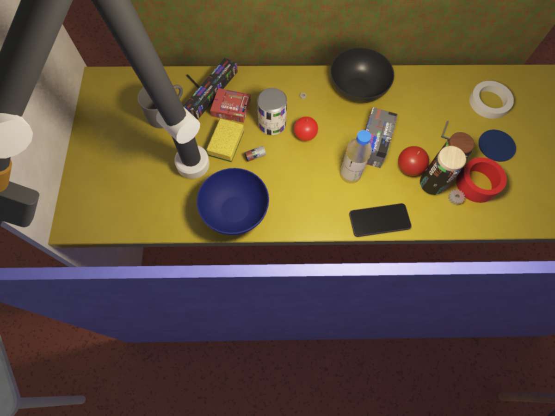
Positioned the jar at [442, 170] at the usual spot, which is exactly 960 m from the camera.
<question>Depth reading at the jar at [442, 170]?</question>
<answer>Roughly 956 millimeters. The 960 m figure must have the wrong number or unit.</answer>
